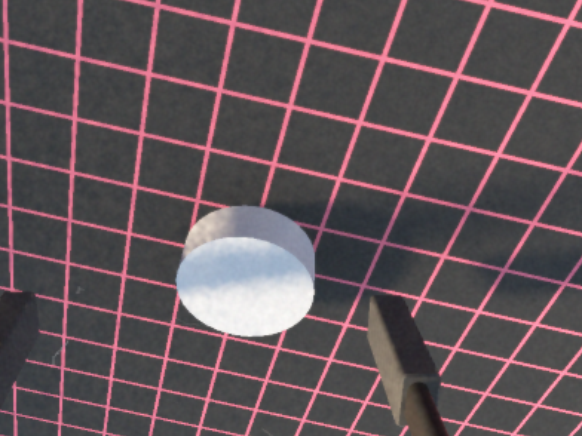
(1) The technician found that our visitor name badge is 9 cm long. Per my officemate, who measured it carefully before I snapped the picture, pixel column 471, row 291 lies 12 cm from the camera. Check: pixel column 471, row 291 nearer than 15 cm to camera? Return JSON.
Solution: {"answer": true}
